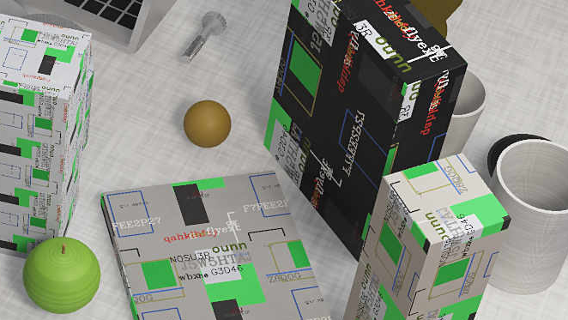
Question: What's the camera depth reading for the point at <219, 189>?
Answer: ~1.46m

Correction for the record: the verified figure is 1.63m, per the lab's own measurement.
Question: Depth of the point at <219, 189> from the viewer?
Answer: 1.63m

